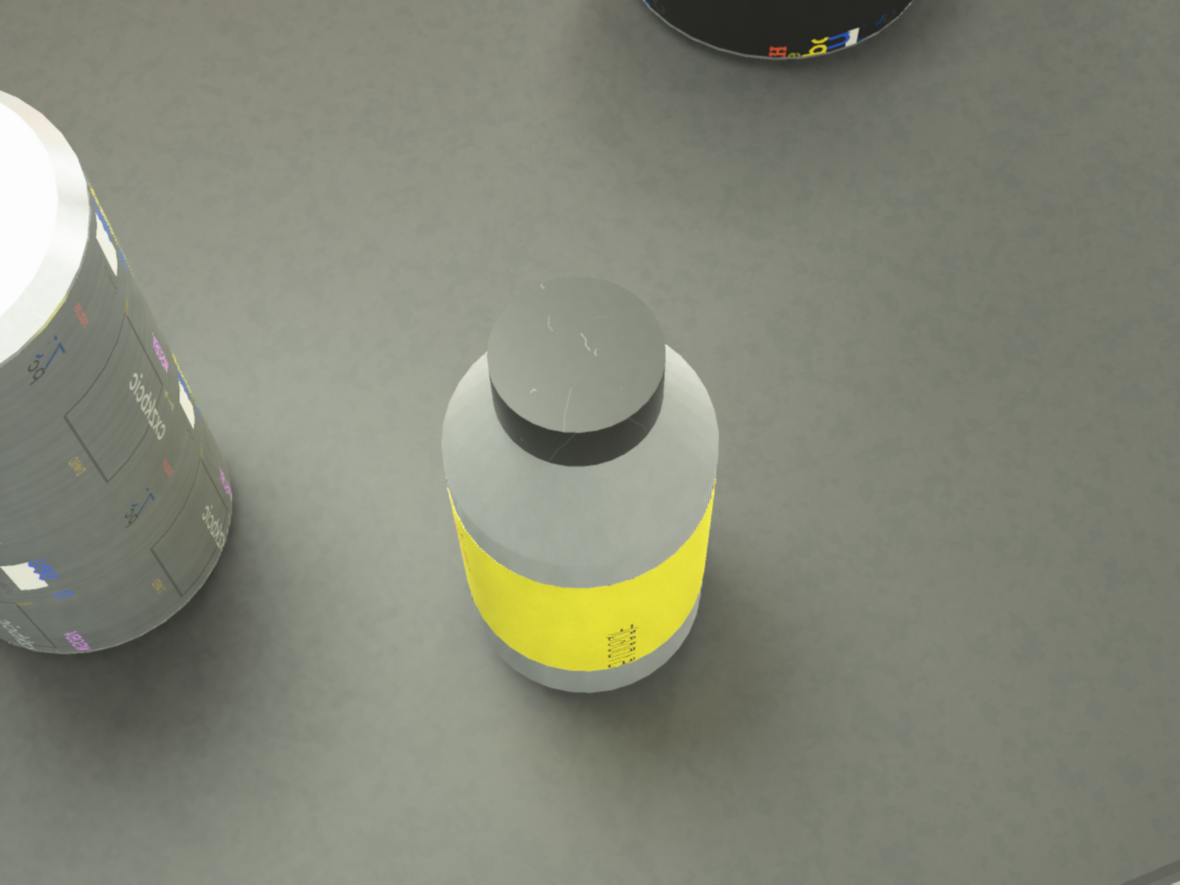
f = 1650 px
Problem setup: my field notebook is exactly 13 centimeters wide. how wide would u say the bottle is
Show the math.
Depth ≈ 30.0 cm
Opposite edges: (453, 509), (717, 458)
Span in pixels = sqrt((717 - 453)^2 + (509 - 458)^2) = 269 px
True span = depth * span in pixels / focal length = 30.0 * 269 / 1650 = 4.9 cm
